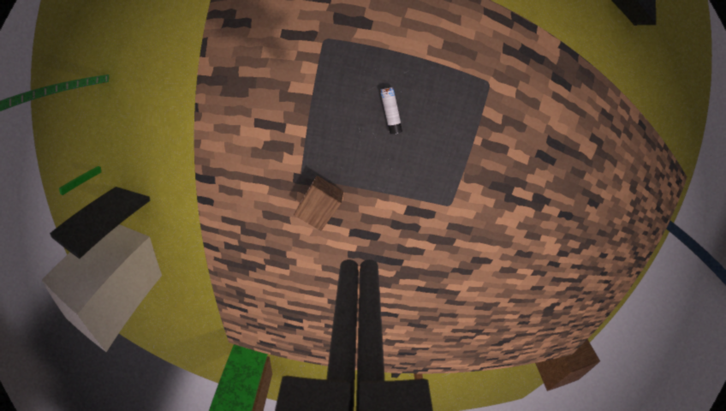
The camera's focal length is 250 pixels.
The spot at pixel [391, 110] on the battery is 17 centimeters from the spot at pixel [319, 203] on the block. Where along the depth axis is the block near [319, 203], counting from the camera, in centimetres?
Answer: 36.9 centimeters
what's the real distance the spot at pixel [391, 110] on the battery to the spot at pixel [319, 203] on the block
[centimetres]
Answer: 17 centimeters
